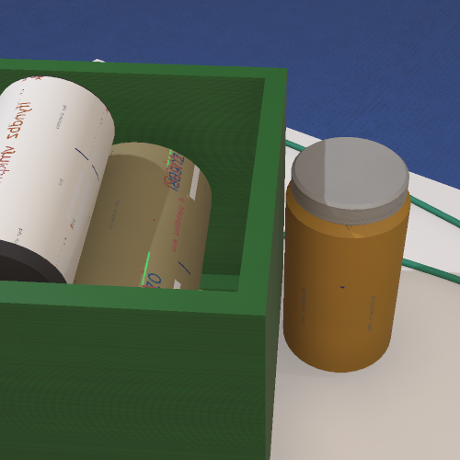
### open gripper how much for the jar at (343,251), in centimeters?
About 6.9 cm.

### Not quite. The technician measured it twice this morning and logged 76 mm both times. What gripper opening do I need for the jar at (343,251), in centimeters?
7.6 cm.

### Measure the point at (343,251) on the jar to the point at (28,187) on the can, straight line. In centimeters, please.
About 19 cm.

